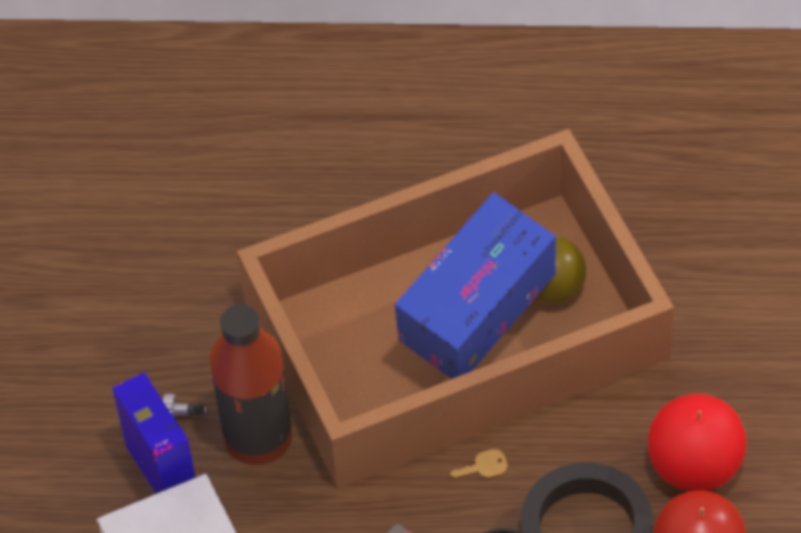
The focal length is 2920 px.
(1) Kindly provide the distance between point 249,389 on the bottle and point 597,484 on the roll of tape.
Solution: 0.29 m
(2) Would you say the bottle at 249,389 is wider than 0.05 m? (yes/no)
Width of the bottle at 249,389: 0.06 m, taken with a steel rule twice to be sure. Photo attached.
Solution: Yes
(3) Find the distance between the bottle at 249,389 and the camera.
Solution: 2.46 m
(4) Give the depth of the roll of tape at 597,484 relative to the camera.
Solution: 2.54 m
